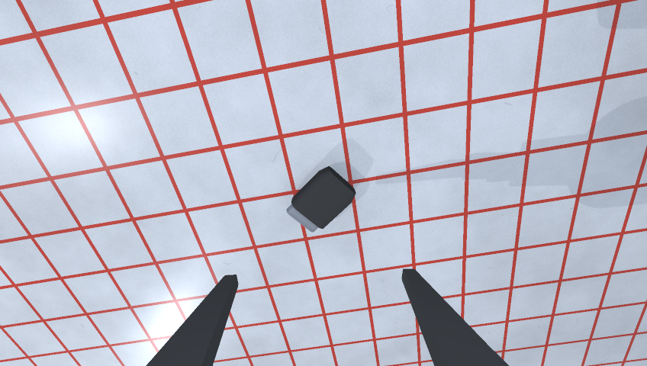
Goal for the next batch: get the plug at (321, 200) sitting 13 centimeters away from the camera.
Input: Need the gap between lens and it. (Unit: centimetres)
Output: 15.2
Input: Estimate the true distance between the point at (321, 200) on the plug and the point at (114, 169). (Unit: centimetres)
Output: 12.3
